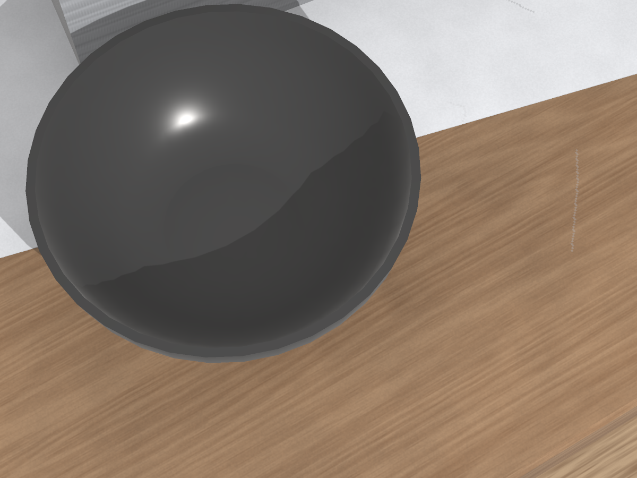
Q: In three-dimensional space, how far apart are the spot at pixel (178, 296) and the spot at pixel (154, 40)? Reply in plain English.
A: It comes to 8.9 cm.
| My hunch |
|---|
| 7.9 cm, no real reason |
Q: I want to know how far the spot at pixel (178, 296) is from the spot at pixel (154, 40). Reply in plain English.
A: 8.9 cm
